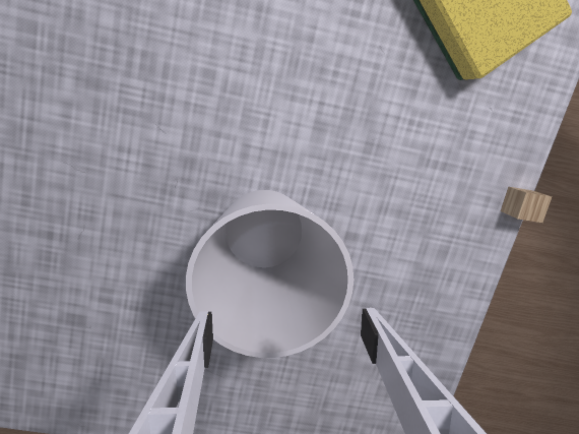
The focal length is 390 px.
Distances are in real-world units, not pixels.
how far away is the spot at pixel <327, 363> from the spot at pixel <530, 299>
0.957 m
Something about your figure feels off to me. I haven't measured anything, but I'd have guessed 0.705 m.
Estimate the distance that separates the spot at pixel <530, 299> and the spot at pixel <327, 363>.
0.957 m
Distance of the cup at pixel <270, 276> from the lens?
0.273 m
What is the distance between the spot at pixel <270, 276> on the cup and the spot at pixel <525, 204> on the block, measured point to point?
0.18 m
